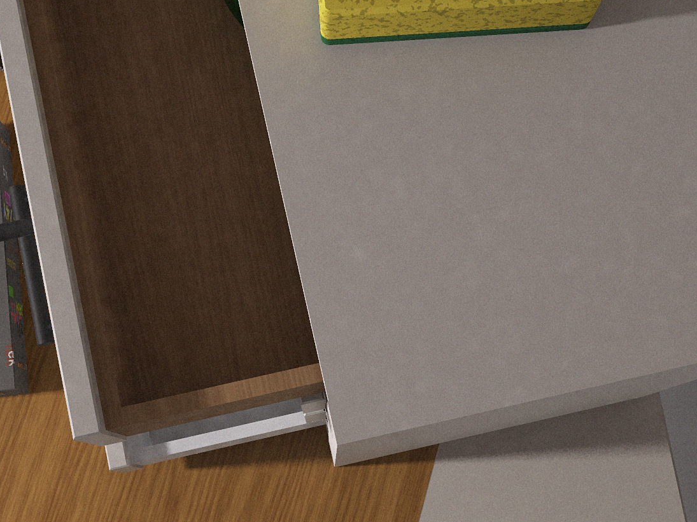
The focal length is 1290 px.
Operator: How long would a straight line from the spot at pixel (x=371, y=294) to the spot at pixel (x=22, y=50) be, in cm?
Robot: That's roughly 18.7cm.
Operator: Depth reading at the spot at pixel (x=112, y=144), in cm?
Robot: About 62cm from the camera.
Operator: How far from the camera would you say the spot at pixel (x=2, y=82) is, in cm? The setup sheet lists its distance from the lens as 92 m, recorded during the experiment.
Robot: I think there's been a mix-up: it looks like 92.5cm, not 92 m.
